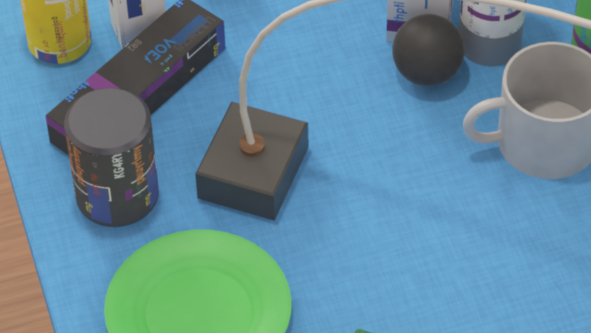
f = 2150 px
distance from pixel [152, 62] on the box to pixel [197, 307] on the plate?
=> 0.25 metres
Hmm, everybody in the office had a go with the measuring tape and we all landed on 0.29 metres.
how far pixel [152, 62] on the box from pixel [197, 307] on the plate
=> 0.29 metres
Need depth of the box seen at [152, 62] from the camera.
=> 2.26 metres
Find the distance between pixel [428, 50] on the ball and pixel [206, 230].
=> 0.3 metres
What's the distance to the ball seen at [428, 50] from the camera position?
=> 2.24 metres
